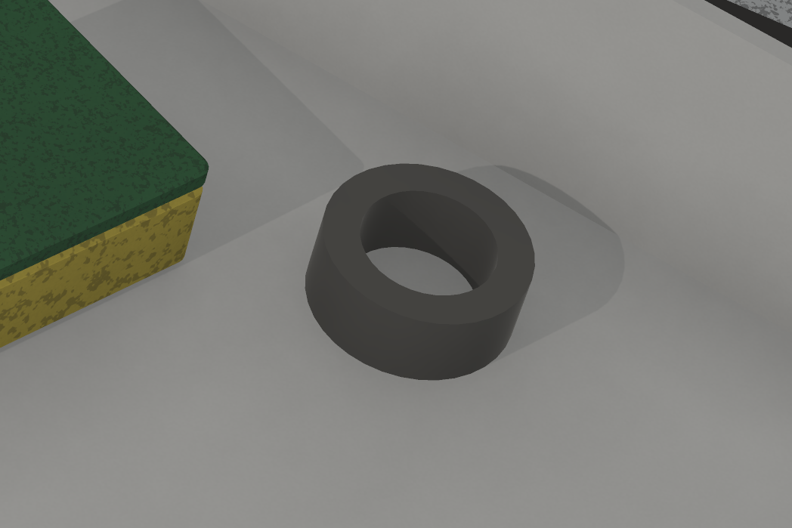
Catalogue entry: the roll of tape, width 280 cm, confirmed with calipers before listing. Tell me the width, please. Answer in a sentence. Roughly 4.8 cm. The 280 cm figure must have the wrong number or unit.
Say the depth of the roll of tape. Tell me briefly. Roughly 85.5 cm.
